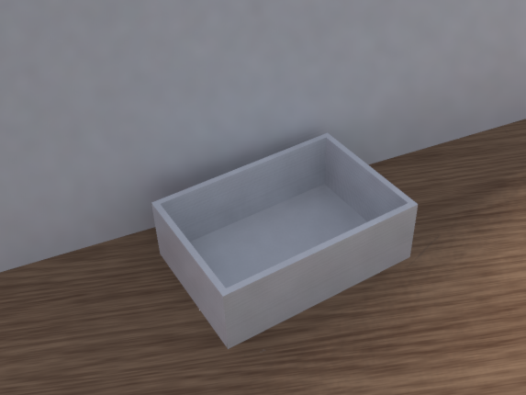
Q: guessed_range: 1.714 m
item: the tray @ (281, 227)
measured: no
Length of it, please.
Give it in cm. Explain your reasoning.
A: Depth ≈ 35.9 cm
Opposite edges: (179, 280), (383, 177)
Span in pixels = √((383 - 179)² + (280 - 177)²) = 229 px
Focal length ≈ 680 px
Actual span = depth × span in pixels / focal length = 35.9 × 229 / 680 = 12.1 cm
